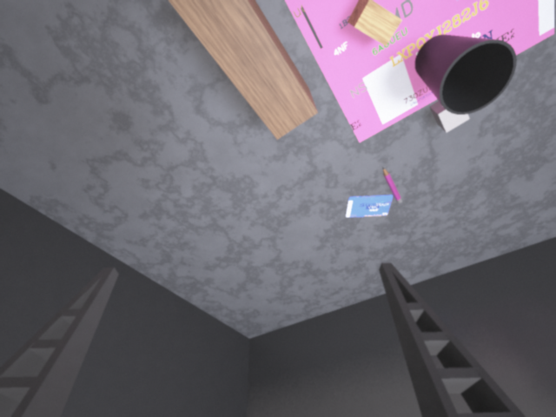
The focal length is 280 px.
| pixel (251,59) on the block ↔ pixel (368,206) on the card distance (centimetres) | 37.2 |
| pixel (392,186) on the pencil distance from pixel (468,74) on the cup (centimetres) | 21 |
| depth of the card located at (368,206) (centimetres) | 56.3 |
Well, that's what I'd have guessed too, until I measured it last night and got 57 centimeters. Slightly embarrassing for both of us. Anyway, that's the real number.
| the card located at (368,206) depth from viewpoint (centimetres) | 57 |
